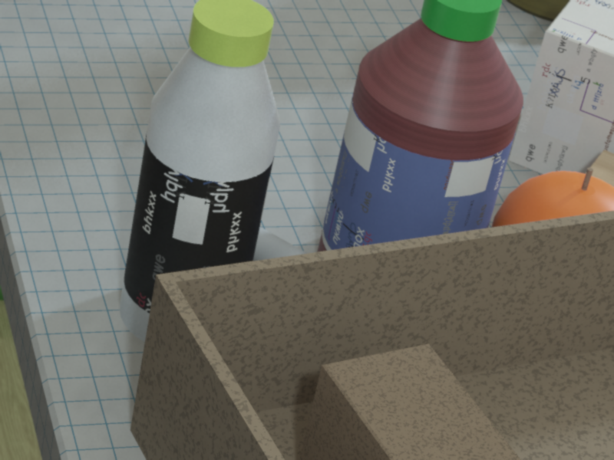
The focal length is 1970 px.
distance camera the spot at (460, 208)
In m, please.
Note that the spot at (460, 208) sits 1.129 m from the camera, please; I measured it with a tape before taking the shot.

1.129 m

